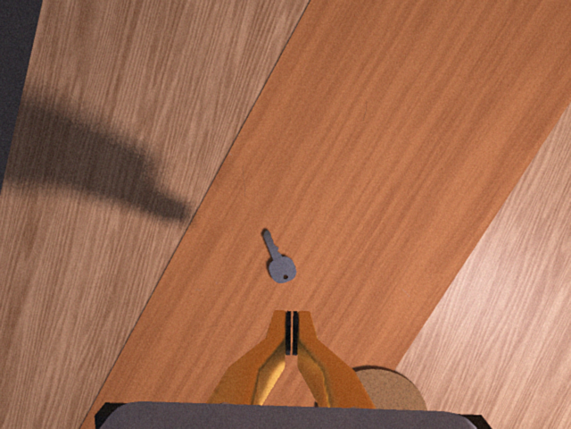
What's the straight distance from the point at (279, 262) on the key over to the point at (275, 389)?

0.114 metres

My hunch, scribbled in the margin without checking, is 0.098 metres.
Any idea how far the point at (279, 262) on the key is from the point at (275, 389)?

0.114 metres

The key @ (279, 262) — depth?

0.258 metres

